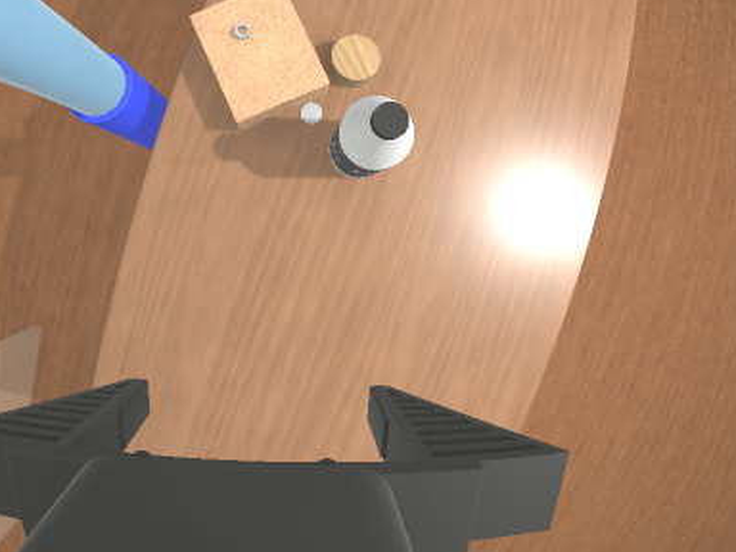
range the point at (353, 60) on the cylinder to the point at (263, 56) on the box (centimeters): 10.2
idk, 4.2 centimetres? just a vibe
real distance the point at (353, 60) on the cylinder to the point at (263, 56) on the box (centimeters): 10.2
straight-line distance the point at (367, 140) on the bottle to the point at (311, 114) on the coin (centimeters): 17.9
